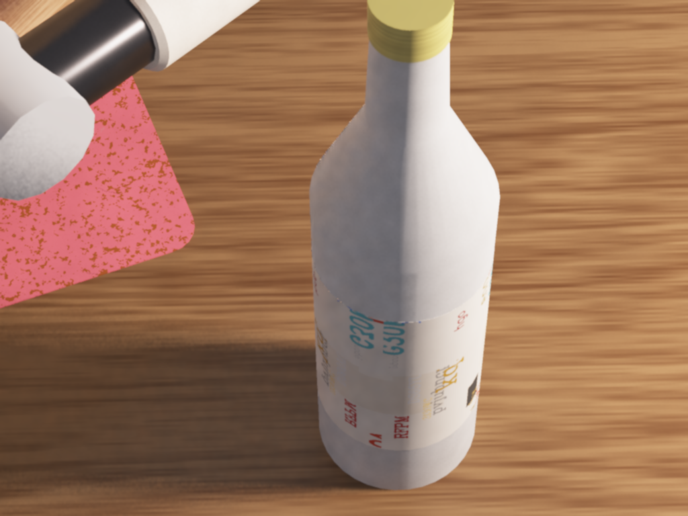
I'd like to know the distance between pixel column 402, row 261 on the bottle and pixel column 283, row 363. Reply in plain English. Around 21 cm, point to point.
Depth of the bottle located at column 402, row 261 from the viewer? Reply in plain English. 69 cm from the camera.
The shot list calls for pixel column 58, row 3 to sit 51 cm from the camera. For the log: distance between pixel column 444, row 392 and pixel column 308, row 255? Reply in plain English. roughly 17 cm
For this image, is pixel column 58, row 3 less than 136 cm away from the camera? yes
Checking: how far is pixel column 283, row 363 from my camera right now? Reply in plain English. Maybe 88 cm.
